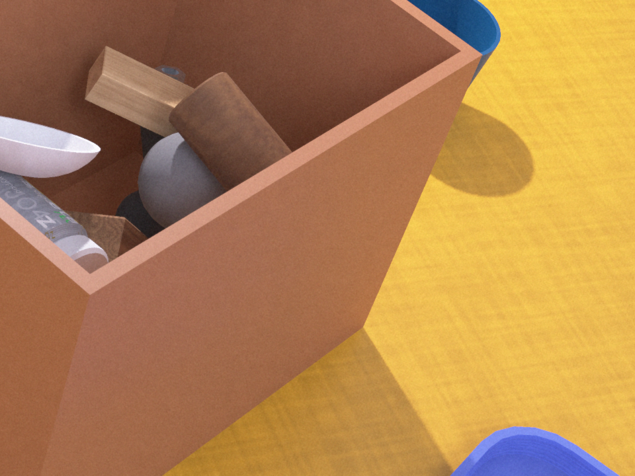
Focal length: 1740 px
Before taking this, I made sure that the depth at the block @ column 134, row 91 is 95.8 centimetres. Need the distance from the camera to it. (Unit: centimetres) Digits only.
95.8

